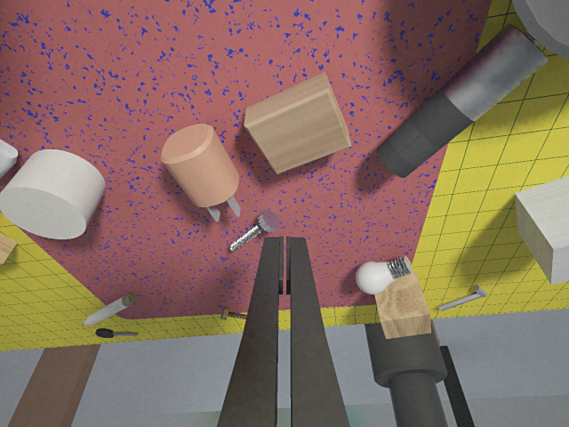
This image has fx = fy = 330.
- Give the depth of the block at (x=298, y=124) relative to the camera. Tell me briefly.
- Approximately 144 mm.
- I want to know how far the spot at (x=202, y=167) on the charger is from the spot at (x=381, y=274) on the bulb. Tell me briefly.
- Around 152 mm.
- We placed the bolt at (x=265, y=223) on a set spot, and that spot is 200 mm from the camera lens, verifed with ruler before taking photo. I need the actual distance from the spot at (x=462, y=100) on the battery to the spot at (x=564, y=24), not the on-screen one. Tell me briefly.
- It comes to 36 mm.
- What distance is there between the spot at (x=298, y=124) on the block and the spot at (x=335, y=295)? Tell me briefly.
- I get 191 mm.
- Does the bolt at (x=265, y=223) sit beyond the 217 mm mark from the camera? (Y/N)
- N
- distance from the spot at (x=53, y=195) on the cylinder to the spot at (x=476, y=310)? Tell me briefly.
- 354 mm
